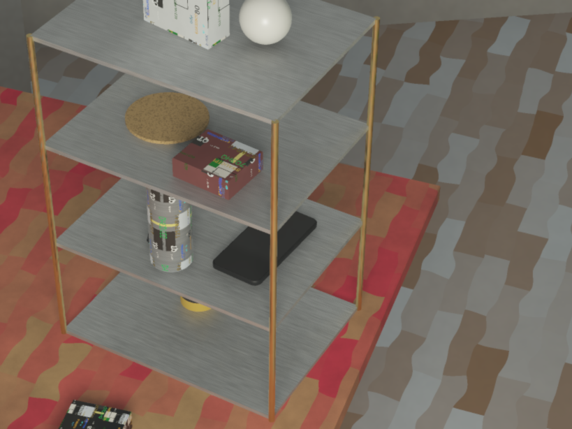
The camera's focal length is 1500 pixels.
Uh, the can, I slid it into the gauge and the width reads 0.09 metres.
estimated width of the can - 0.09 metres
